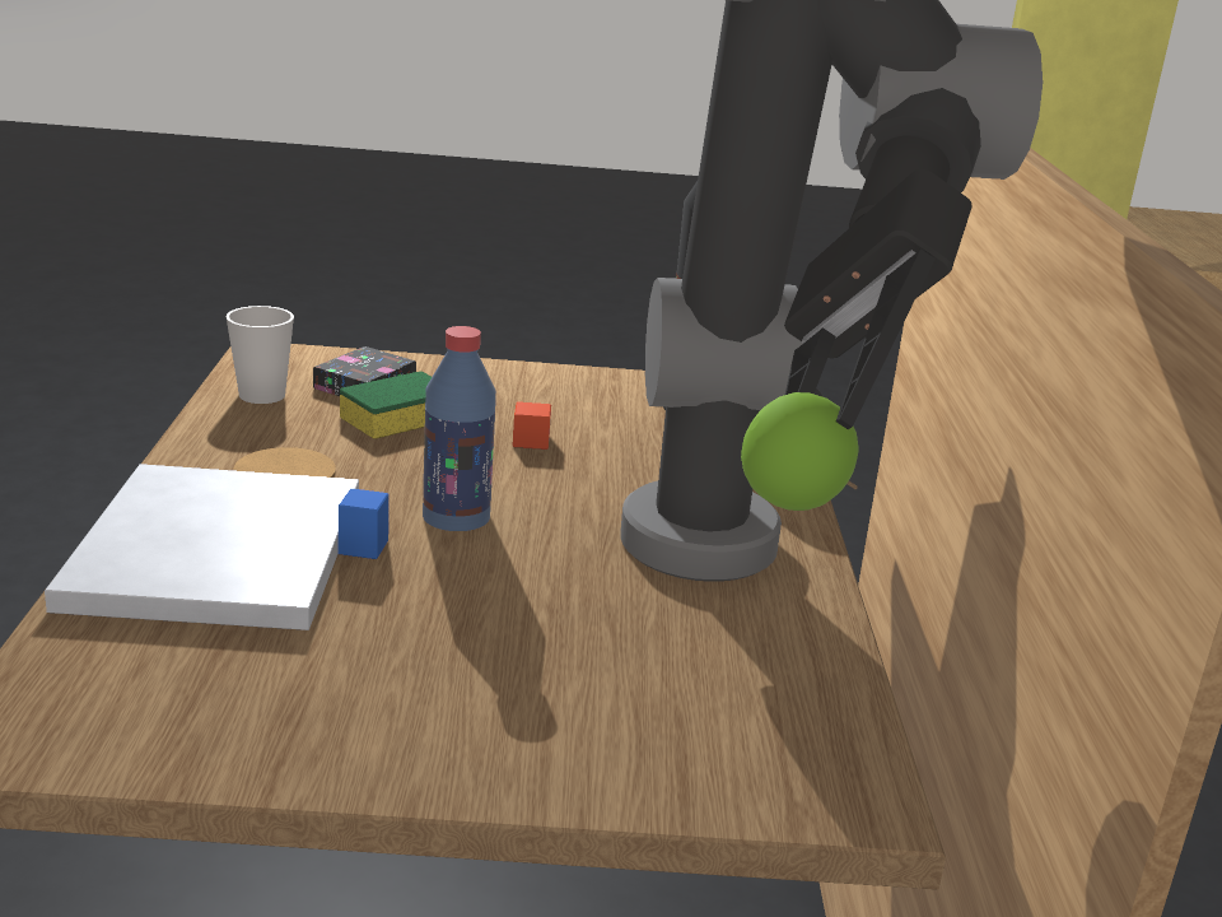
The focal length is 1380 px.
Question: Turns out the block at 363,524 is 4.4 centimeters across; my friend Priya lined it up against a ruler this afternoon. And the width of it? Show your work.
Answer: Physical size = 4.4 cm (given)
There's nothing to calculate: the width is 4.4 cm.
